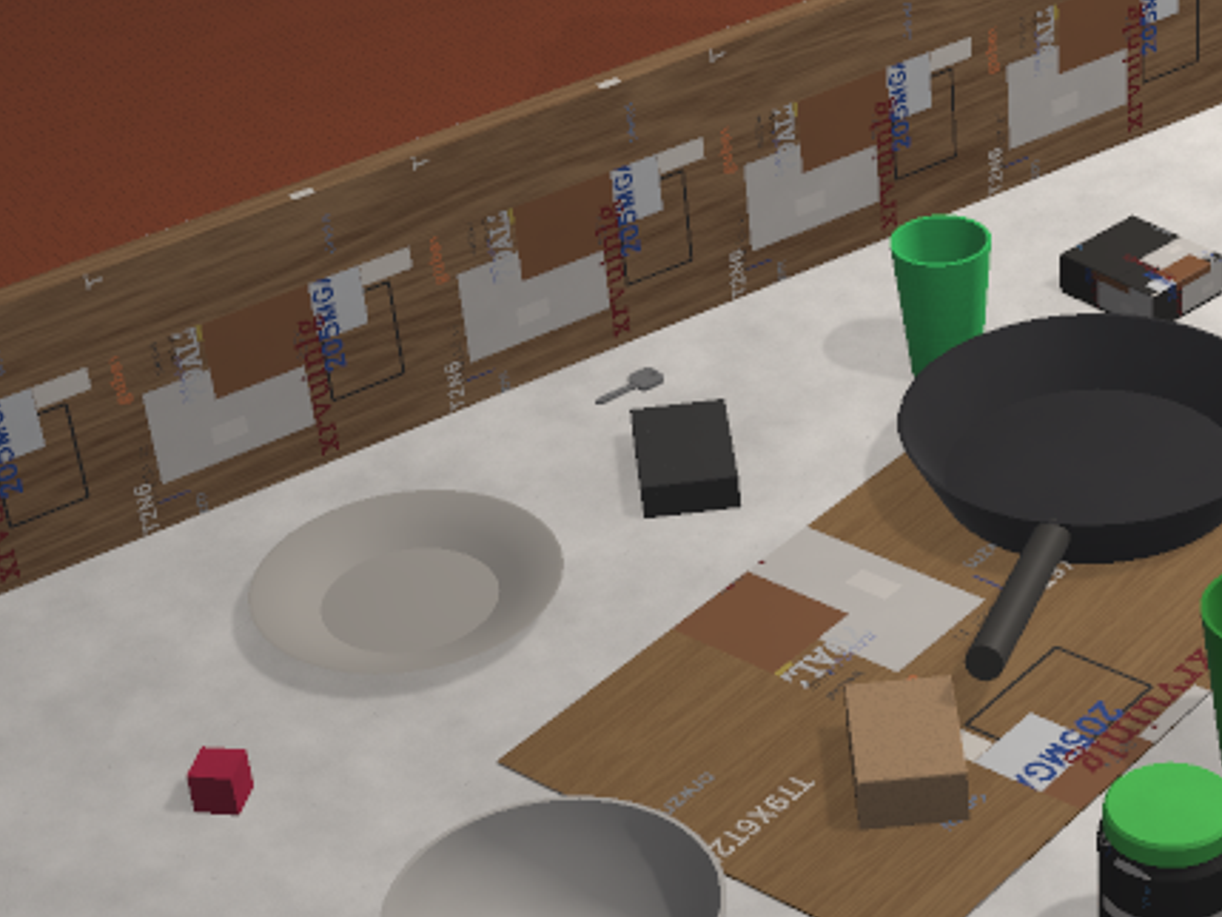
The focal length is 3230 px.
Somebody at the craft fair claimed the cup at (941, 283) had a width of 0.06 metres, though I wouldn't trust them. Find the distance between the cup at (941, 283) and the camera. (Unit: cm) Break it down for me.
True span ≈ 5.5 cm
Edge pixels: (902, 299), (986, 284)
Span in the image = sqrt((986 - 902)^2 + (299 - 284)^2) = 85 px
Distance = focal length * true span / span in the image = 3230 * 5.5 / 85 = 209.0 cm
